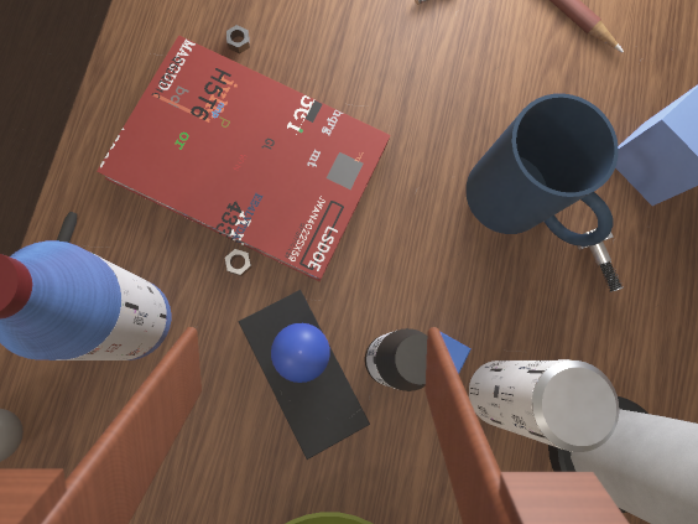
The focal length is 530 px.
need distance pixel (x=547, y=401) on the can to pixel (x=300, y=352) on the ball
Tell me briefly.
It's about 6.3 inches.
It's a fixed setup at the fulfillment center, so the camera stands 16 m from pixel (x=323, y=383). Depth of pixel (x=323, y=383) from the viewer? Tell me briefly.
That 16 m doesn't fit this picture. I'd estimate 15.9 inches.
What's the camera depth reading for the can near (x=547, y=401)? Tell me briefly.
It's 12.2 inches away.
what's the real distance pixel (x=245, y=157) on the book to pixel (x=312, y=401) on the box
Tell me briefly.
Around 8.1 inches.
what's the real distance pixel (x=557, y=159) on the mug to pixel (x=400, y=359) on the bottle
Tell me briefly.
About 9.4 inches.
